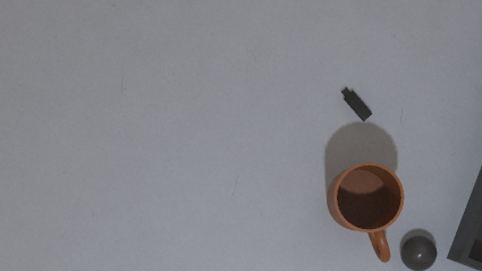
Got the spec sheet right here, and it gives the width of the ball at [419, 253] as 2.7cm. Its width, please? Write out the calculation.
Actual size ≈ 2.7 cm, as given
Answer: 2.7 cm
